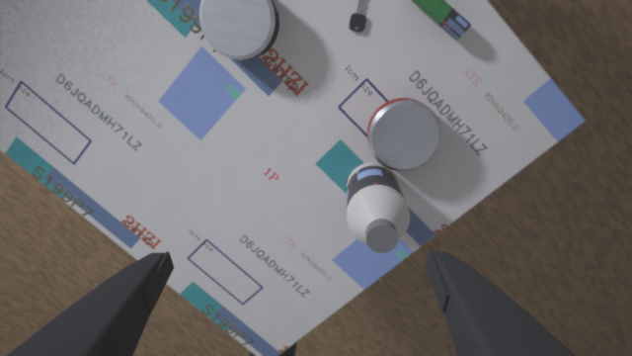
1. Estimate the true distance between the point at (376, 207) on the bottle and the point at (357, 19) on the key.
I'd say 21.7 centimeters.
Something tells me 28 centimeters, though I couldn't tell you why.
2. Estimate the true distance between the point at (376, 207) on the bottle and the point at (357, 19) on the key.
Around 21.7 centimeters, point to point.
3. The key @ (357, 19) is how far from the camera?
It's about 39.1 centimeters away.
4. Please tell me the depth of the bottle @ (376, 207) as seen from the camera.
It's 34 centimeters away.
